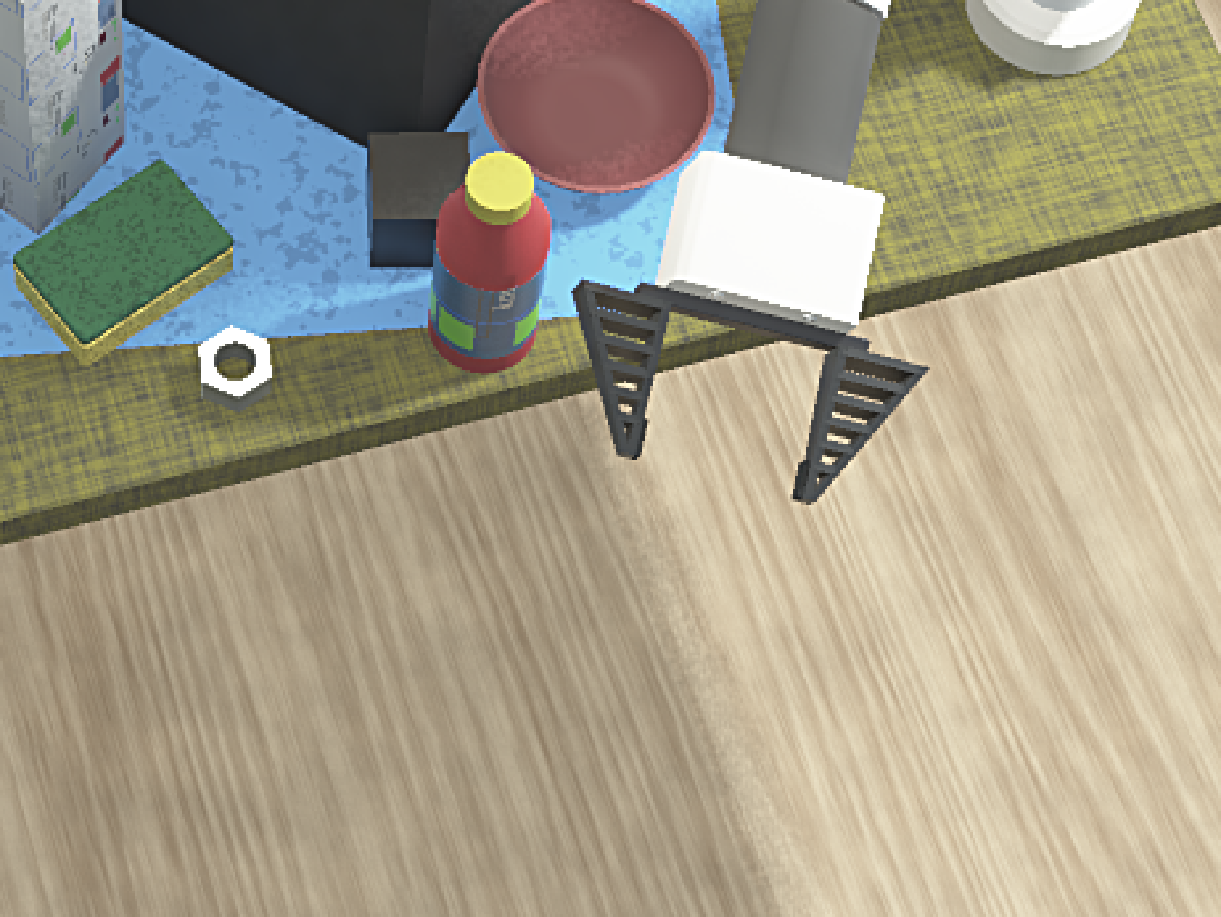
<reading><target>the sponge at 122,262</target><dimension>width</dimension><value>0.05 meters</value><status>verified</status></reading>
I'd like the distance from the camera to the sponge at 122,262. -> The camera is 1.48 meters from the sponge at 122,262.
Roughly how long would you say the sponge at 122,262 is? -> 0.07 meters end to end.
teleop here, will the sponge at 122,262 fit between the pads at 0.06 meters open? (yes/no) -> yes
